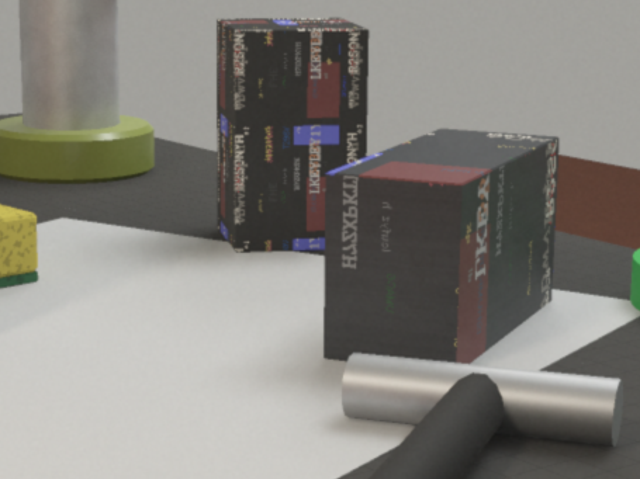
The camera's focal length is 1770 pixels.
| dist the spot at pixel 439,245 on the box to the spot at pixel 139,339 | 160 millimeters |
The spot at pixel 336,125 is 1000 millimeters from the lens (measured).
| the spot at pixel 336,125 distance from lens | 1000 millimeters |
